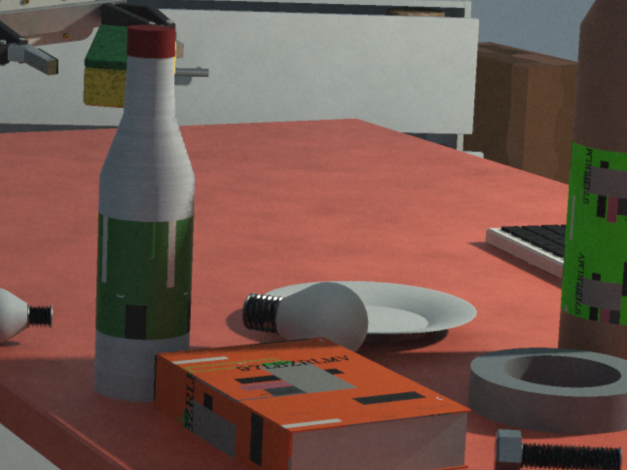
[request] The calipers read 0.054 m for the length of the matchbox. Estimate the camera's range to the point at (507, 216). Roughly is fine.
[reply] 2 m
